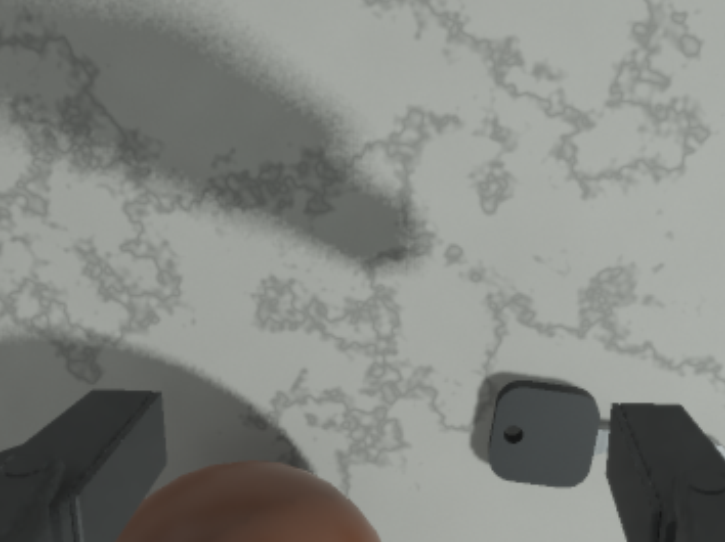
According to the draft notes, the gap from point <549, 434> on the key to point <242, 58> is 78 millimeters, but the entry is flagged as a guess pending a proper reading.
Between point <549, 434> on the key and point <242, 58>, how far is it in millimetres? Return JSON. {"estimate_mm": 94}
